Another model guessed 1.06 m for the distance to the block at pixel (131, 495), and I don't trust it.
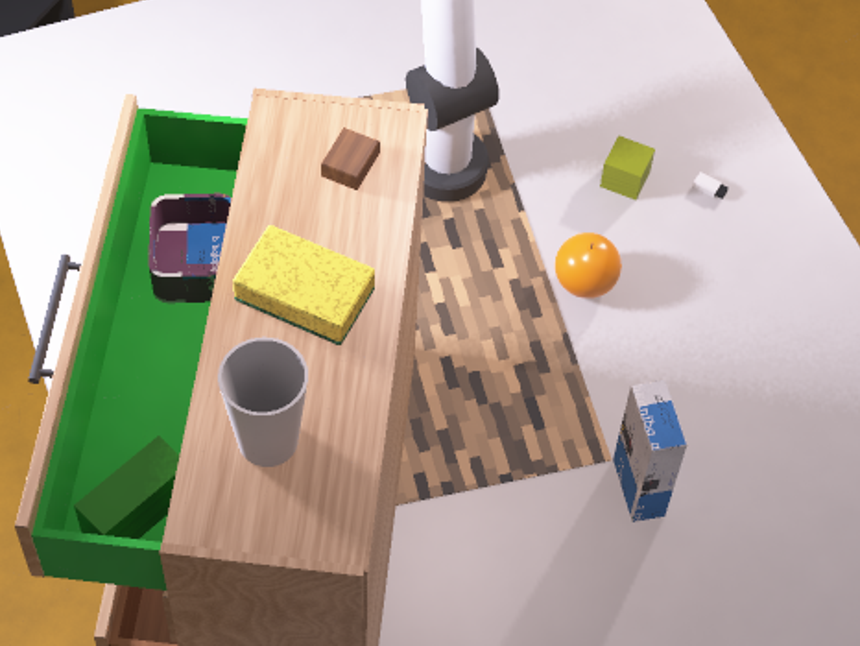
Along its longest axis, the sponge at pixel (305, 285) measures 0.12 m.
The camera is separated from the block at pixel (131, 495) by 1.67 m.
